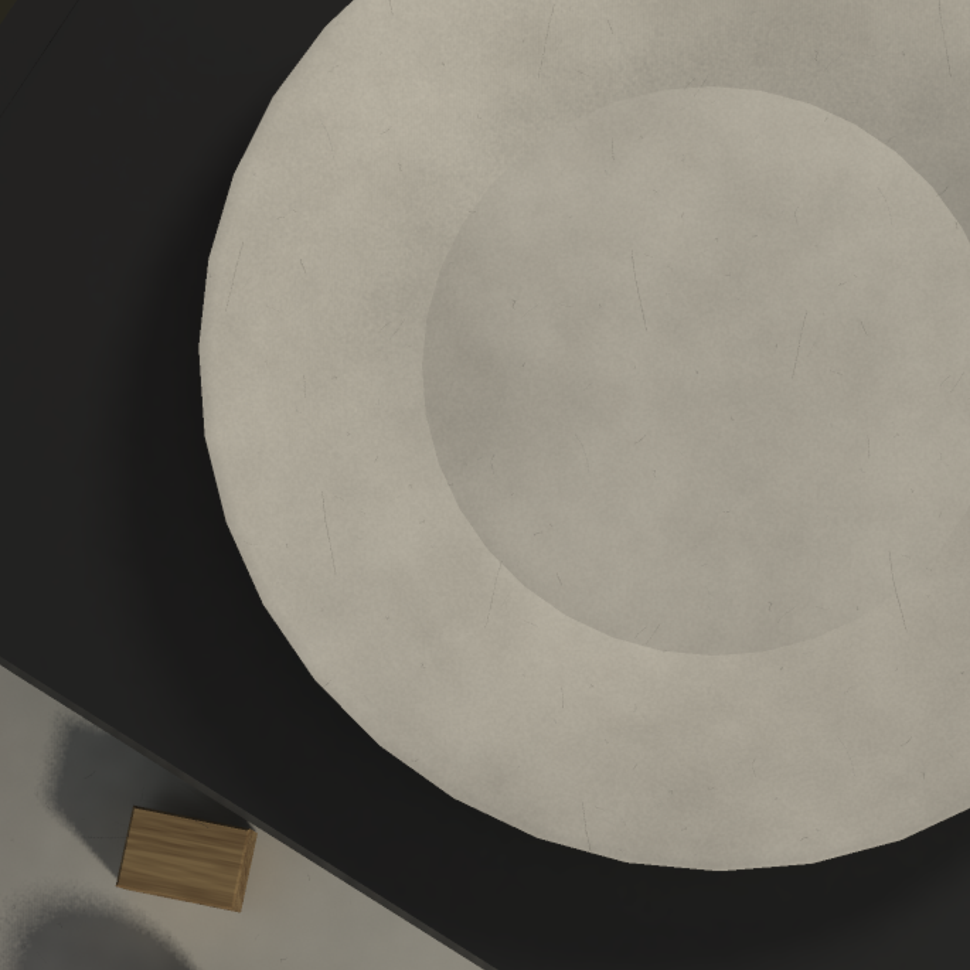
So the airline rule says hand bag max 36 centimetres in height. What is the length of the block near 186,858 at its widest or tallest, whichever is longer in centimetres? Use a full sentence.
The longest visible dimension of the block near 186,858 is 4.5 centimeters.
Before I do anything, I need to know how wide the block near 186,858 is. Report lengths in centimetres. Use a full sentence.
The block near 186,858 has a width of 2.9 centimeters.
